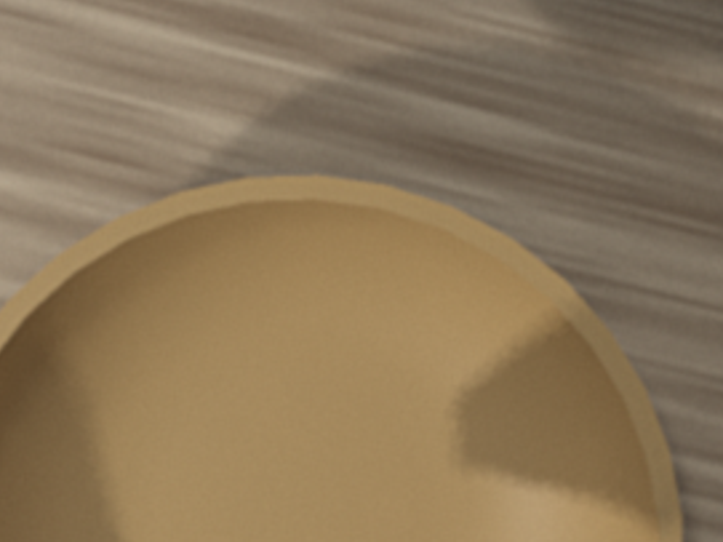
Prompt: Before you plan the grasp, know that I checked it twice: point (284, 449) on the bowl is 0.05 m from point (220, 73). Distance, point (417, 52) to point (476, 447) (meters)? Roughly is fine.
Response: 0.05 m

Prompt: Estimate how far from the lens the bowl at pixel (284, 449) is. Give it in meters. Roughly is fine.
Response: 0.17 m

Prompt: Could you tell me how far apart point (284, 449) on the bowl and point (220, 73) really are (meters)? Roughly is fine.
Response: 0.05 m

